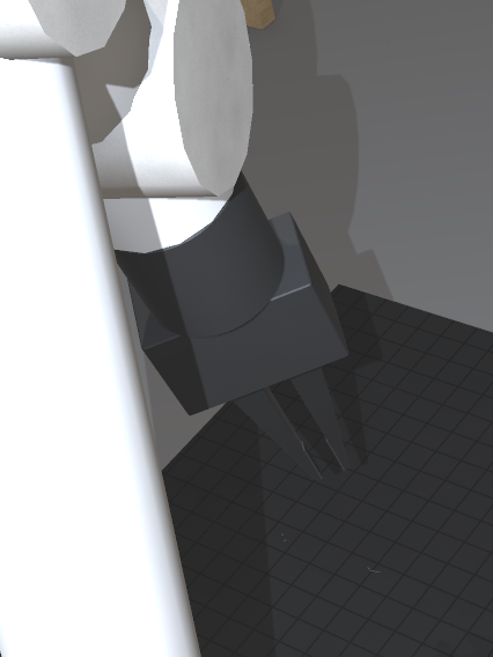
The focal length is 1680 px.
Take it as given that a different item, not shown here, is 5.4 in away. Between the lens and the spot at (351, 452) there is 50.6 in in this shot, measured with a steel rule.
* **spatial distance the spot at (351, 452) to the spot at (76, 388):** 27.6 in
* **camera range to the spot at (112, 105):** 26.9 in
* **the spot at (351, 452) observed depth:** 50.6 in
